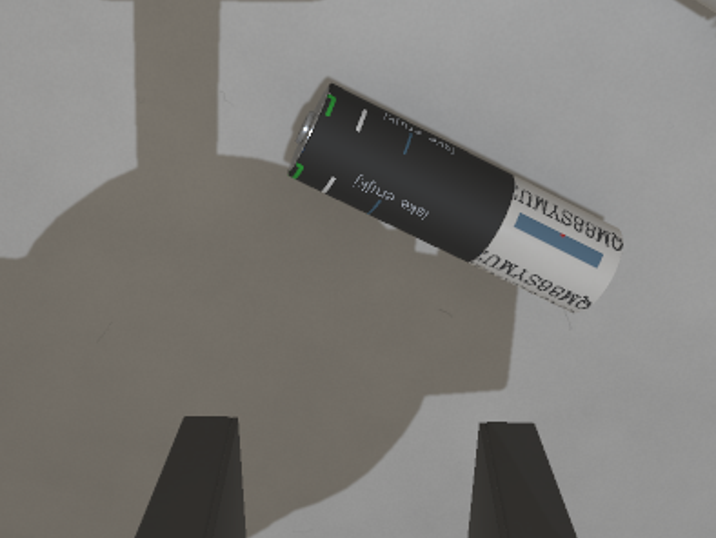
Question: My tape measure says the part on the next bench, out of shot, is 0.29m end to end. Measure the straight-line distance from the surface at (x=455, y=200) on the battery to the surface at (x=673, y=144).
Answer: It comes to 0.052m.

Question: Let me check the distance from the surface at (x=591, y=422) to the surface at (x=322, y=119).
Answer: Around 0.111m, point to point.

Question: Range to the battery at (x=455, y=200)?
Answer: About 0.174m.

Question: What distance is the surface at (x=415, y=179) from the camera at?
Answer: About 0.172m from the camera.

